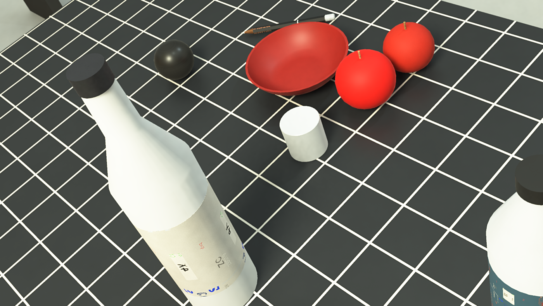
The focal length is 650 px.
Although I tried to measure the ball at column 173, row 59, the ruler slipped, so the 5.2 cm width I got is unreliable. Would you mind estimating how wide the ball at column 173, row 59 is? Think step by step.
Distance from the camera: about 90.8 cm
Edge pixels: (159, 45), (188, 73)
Size in the image = sqrt((188 - 159)^2 + (73 - 45)^2) = 40 px
True size = distance from the camera * size in the image / focal length = 90.8 * 40 / 650 = 5.6 cm
